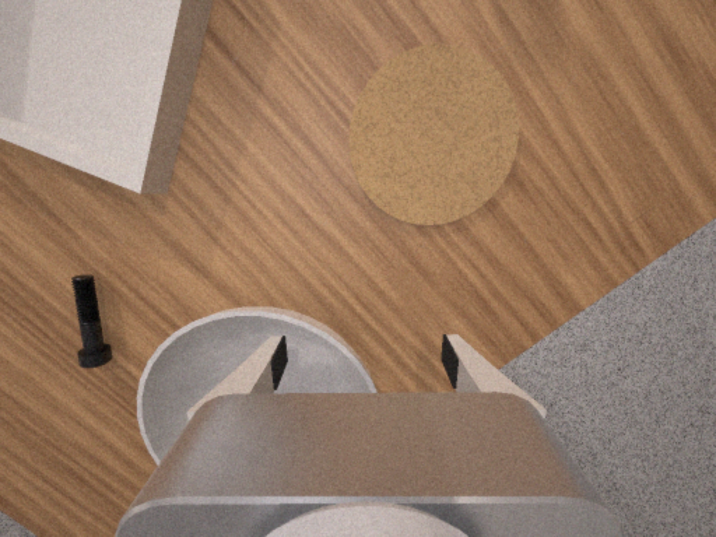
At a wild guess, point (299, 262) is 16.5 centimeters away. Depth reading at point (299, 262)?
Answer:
21 centimeters
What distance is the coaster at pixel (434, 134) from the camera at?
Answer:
18.4 centimeters
